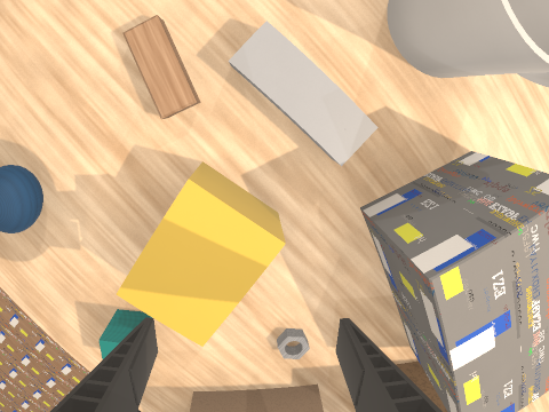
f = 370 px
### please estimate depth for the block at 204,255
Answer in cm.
about 17 cm

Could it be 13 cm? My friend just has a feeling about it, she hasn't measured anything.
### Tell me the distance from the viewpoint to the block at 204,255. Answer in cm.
about 17 cm

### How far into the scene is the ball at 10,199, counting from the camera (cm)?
about 17 cm

